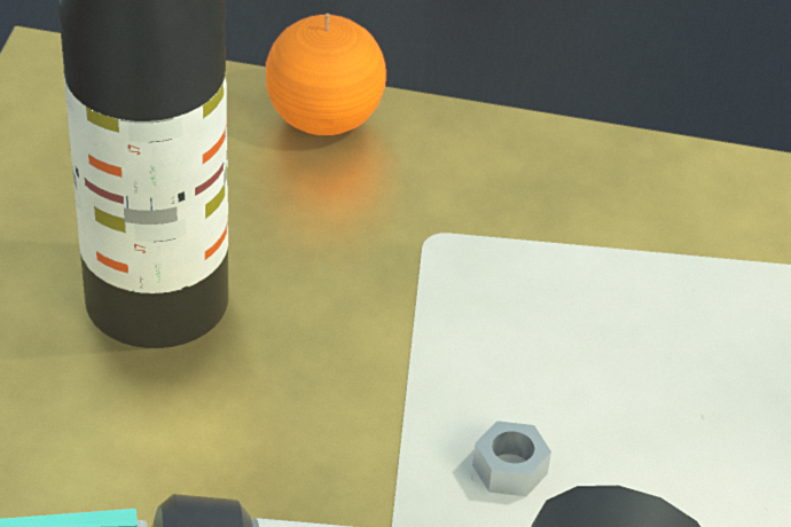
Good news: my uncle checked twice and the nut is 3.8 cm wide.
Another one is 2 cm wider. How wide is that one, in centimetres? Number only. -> 5.8
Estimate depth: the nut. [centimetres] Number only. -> 101.7
